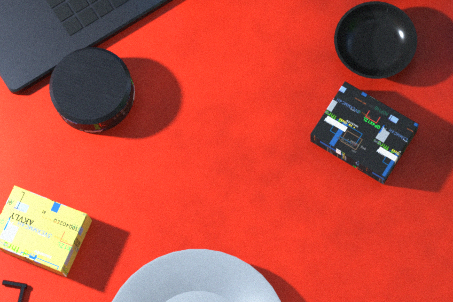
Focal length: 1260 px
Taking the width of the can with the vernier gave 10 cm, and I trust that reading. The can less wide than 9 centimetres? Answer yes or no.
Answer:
No
